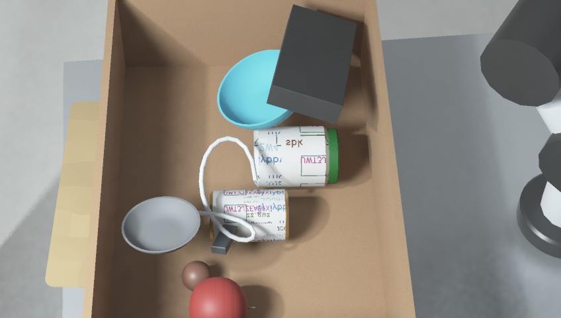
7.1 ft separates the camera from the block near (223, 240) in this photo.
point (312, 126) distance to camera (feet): 7.6
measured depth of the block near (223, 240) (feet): 7.1
